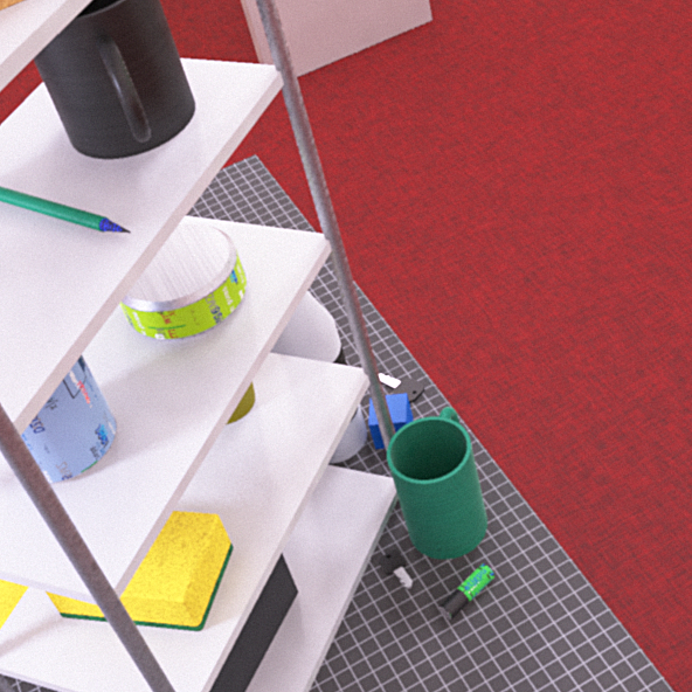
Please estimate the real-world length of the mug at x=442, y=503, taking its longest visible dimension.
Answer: 11.6 cm.
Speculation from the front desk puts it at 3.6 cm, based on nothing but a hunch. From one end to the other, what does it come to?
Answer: 11.6 cm.
